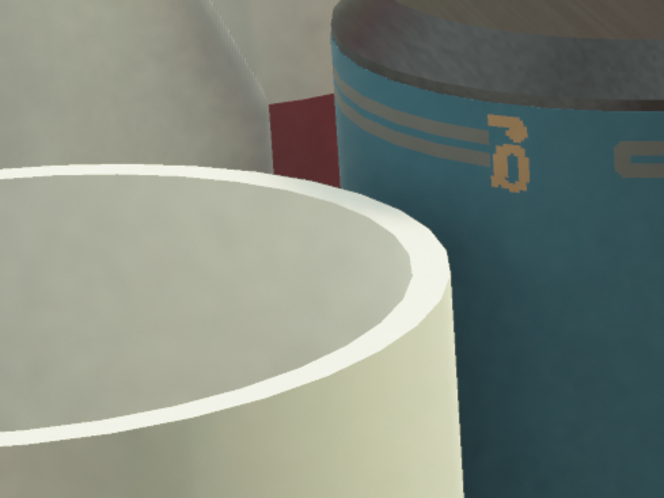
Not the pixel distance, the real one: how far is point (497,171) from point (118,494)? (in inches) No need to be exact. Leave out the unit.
2
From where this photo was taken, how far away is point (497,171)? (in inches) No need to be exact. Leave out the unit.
14
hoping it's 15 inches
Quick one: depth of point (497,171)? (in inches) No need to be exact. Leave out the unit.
14
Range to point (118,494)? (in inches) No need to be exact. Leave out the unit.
12
